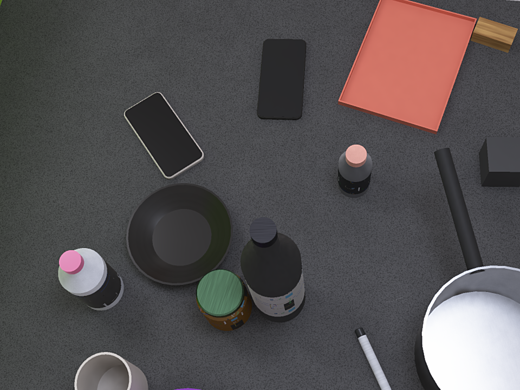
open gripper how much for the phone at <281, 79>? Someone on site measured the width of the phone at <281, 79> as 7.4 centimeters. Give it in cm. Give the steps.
Actual size = 7.4 cm (from the question)
So the width is 7.4 cm.
